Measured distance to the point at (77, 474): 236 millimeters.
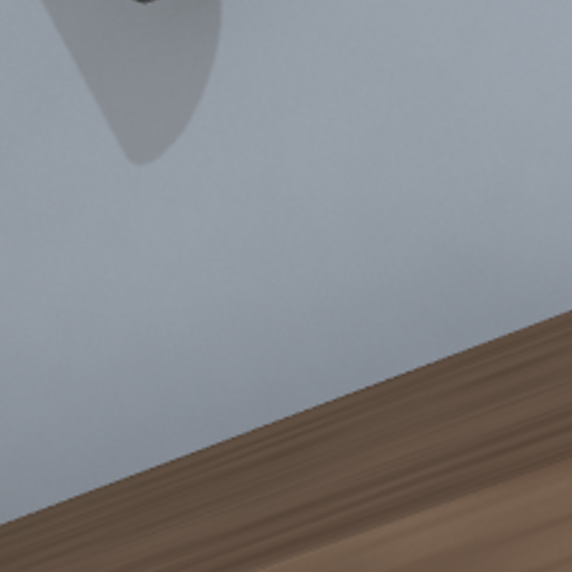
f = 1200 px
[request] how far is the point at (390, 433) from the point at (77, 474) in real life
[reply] 70 millimeters.
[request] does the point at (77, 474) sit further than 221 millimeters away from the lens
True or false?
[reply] True.
